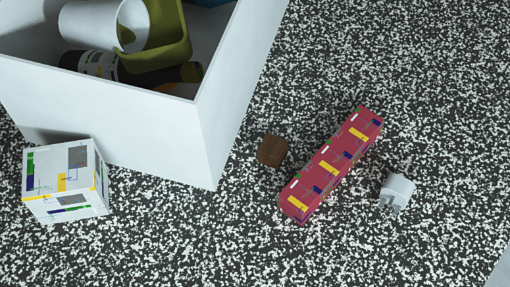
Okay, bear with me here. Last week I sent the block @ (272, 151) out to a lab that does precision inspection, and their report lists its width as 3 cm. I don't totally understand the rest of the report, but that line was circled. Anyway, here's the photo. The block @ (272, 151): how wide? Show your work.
Physical size ≈ 3.0 cm (given)
Answer: 3.0 cm
